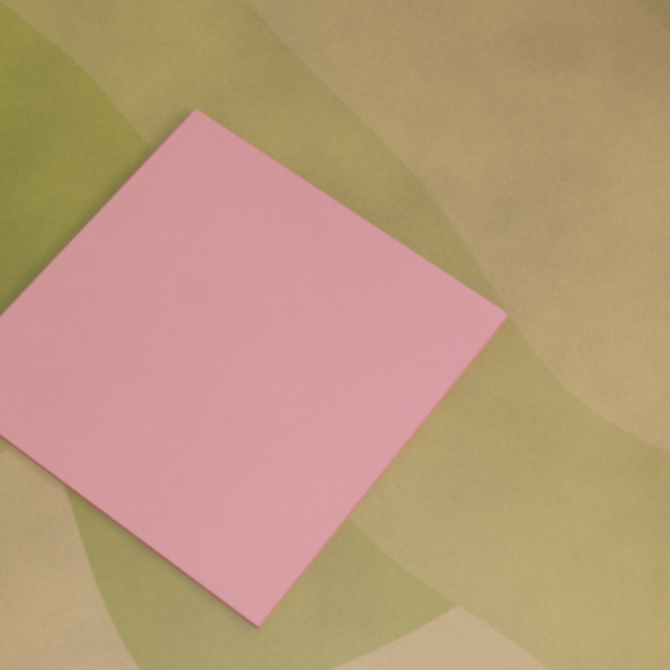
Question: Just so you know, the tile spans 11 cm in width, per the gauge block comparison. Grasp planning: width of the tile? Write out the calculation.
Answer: Physical size ~ 11.0 cm (given)
So the width is 11.0 cm.
